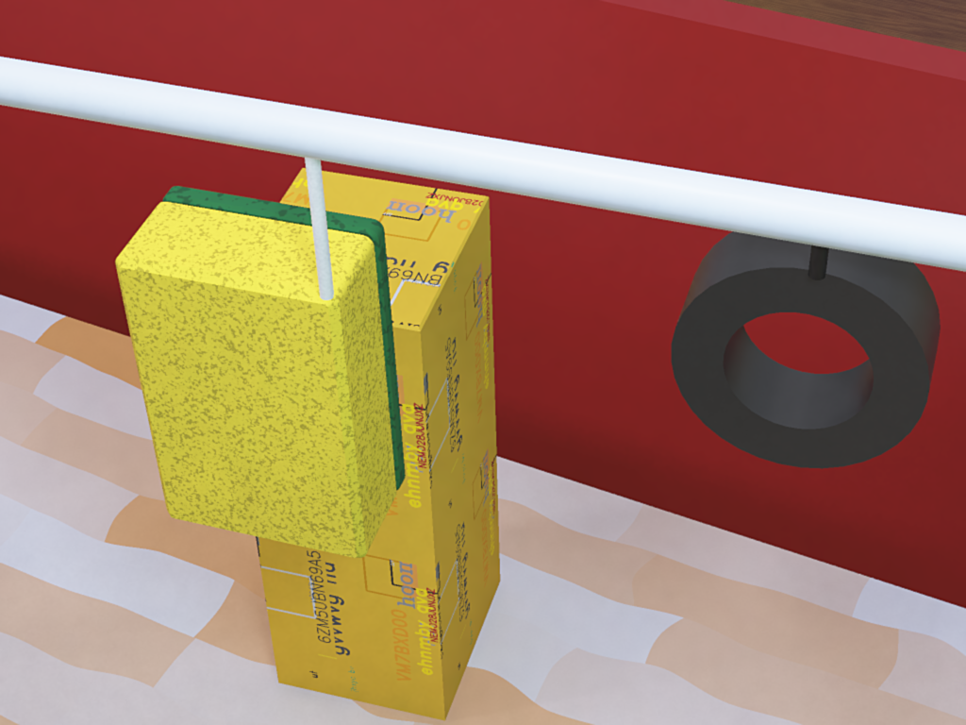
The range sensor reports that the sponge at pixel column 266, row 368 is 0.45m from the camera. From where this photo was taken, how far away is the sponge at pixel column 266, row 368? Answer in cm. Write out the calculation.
Distance ≈ 45.0 cm (as stated)
So the depth is 45.0 cm.
